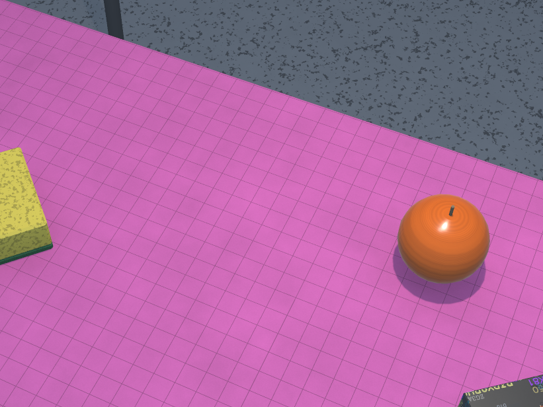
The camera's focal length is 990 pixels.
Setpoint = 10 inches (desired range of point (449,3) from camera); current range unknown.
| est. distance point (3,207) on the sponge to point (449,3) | 56 inches |
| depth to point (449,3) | 79.5 inches |
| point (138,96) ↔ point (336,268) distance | 10 inches |
